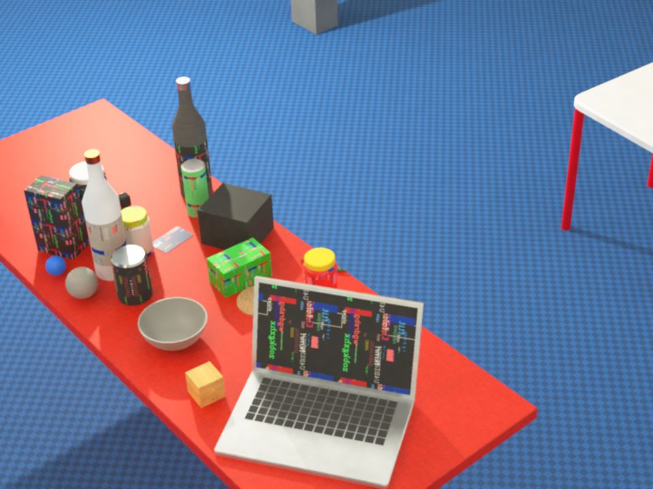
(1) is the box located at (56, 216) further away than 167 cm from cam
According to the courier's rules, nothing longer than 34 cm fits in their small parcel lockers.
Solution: Yes.
